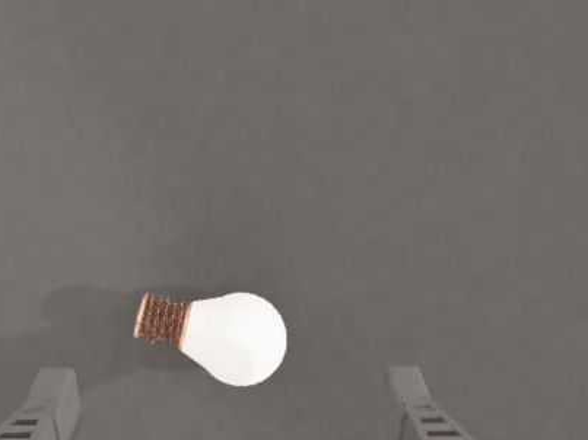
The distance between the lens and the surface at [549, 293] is 0.2 metres.
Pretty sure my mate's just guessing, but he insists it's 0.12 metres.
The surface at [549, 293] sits 0.2 metres from the camera.
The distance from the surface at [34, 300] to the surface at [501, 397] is 0.15 metres.
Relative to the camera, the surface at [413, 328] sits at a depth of 0.19 metres.
